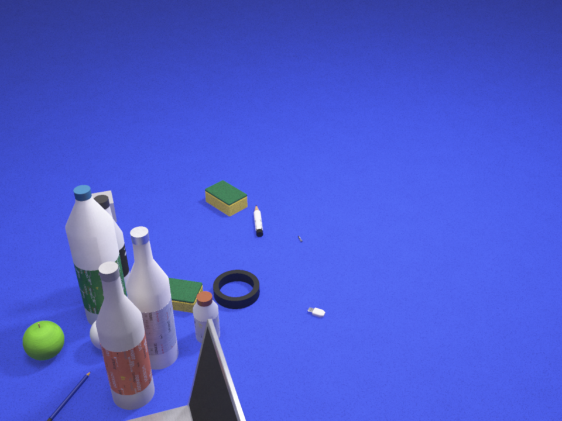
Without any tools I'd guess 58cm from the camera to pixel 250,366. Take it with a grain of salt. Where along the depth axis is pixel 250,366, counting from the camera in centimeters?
126cm
